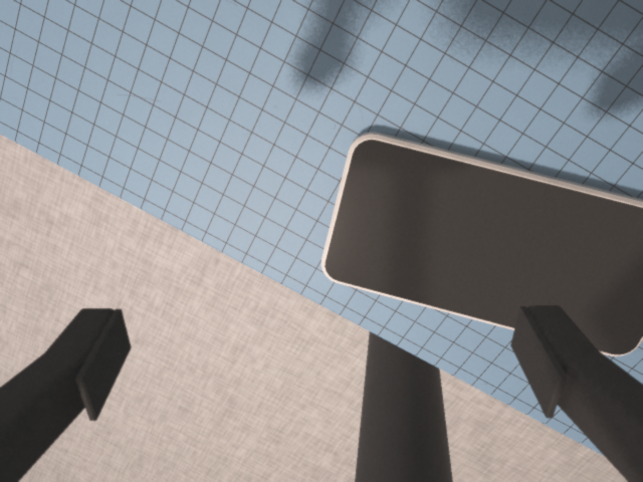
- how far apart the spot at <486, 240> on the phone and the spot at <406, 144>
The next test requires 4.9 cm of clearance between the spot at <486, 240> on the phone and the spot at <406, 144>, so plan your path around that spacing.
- 5.8 cm
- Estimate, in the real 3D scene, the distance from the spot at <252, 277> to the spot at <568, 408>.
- 94.4 cm
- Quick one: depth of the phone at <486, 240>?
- 22.7 cm
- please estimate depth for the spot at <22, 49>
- 23.1 cm
